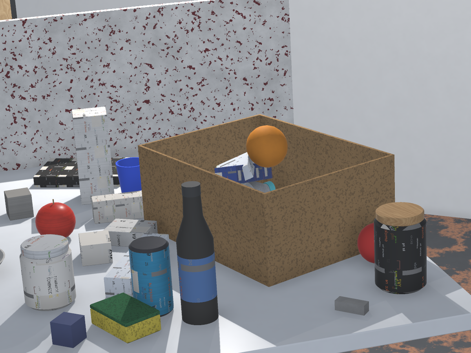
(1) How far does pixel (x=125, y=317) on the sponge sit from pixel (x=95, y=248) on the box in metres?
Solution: 0.32 m
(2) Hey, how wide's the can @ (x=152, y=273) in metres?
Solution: 0.07 m
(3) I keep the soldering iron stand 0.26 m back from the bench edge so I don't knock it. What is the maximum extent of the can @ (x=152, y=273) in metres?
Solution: 0.12 m
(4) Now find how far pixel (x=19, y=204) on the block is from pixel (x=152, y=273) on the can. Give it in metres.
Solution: 0.6 m
